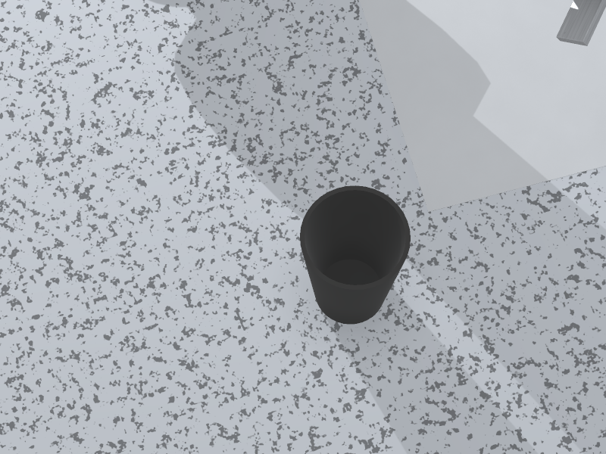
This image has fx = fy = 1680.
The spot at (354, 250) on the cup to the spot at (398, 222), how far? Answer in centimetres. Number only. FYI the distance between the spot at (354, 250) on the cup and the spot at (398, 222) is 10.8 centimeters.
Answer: 10.8
